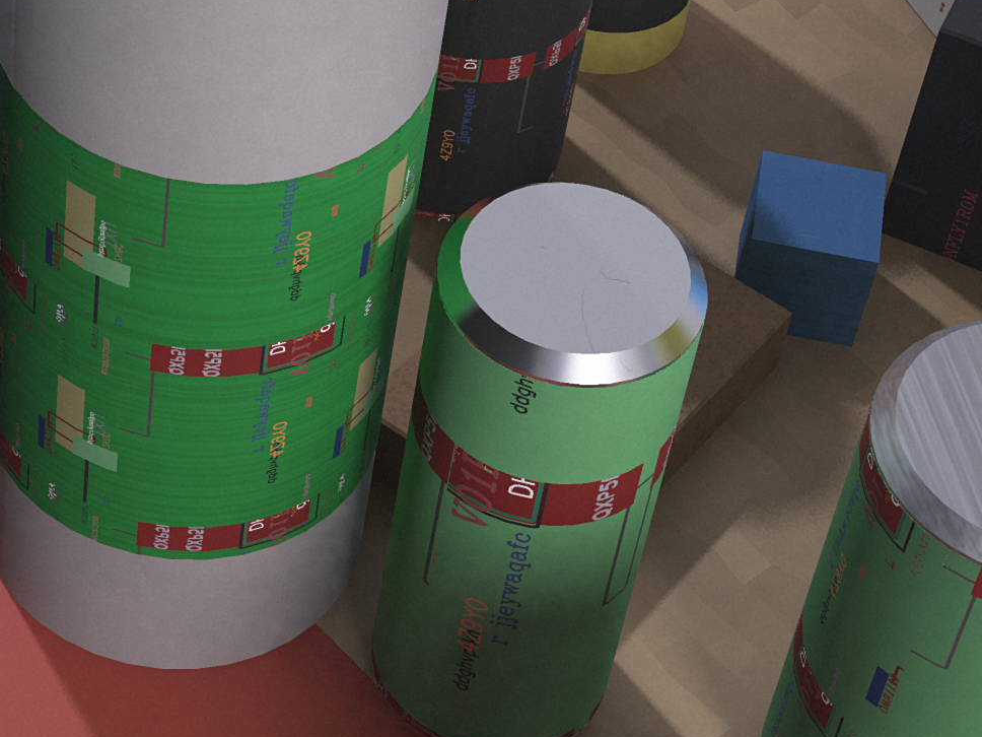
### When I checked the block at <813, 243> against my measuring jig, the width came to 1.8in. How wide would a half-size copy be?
0.9in.

